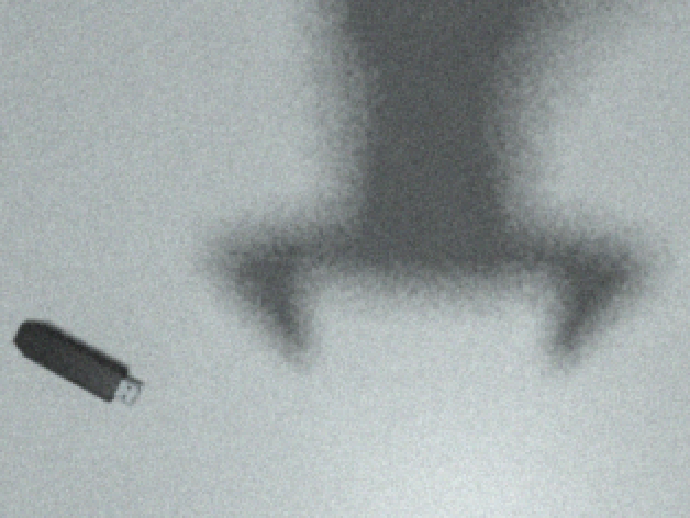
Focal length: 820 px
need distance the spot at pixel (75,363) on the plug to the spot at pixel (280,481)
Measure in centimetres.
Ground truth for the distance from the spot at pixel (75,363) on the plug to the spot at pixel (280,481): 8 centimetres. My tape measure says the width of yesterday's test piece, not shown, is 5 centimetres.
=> 8 cm
